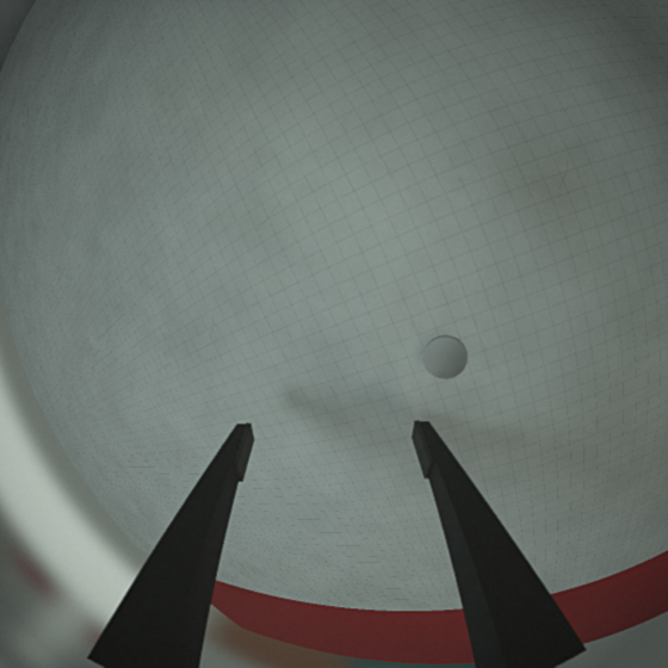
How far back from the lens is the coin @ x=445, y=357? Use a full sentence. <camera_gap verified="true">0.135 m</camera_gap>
In camera coordinates, the coin @ x=445, y=357 has a depth of 0.135 m.
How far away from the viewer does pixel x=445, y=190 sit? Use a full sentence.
Pixel x=445, y=190 is at a depth of 0.114 m.
